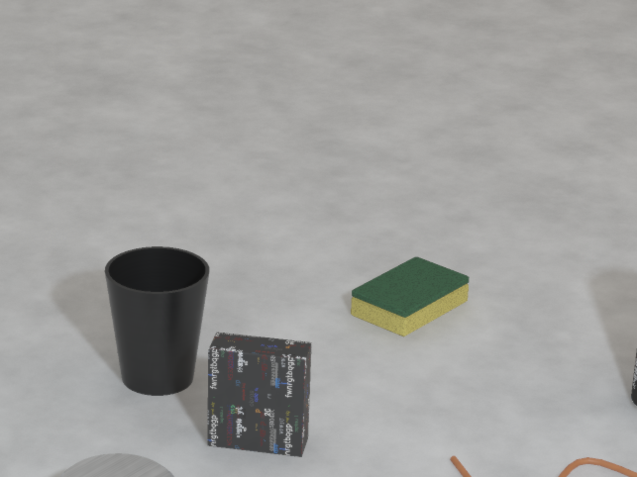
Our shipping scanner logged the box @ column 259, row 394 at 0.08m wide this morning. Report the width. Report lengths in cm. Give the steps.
Physical size = 8.0 cm (your figure)
No estimate is needed, so the answer is 8.0 cm.
